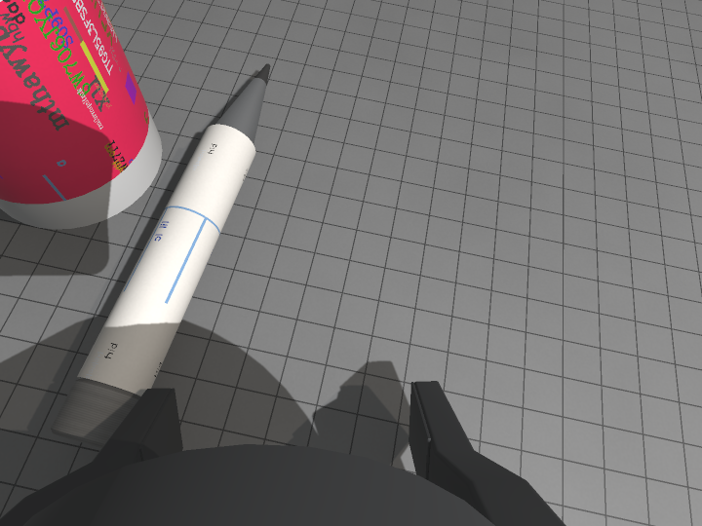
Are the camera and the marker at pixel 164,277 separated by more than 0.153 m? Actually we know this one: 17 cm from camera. yes
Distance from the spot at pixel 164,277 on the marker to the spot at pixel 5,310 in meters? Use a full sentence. The Euclidean distance from the spot at pixel 164,277 on the marker to the spot at pixel 5,310 measures 0.069 m.
